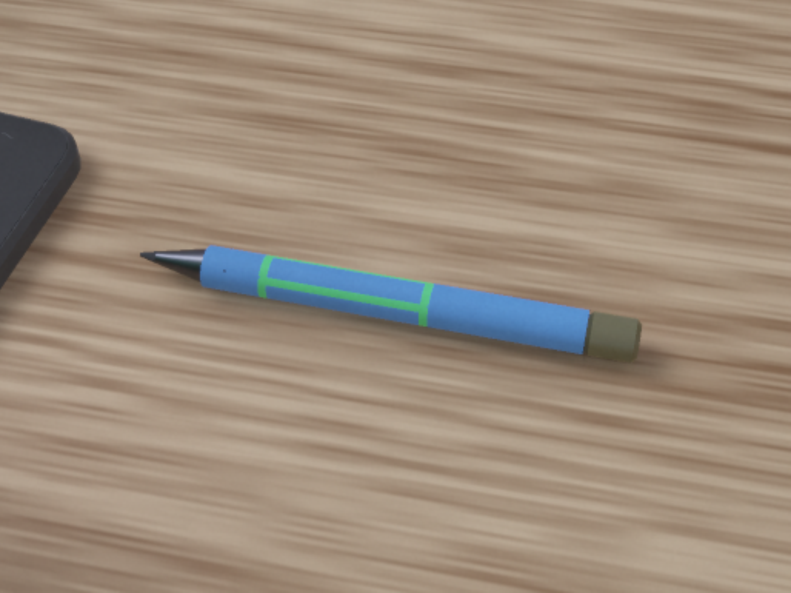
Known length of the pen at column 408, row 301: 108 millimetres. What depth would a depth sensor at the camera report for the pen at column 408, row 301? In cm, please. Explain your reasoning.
Actual size = 10.8 cm, as given
Edge pixels: (140, 254), (639, 341)
Size in pixels = sqrt((639 - 140)^2 + (341 - 254)^2) = 507 px
Focal length ≈ 1310 px
Depth = focal length * actual size / size in pixels = 1310 * 10.8 / 507 = 27.9 cm
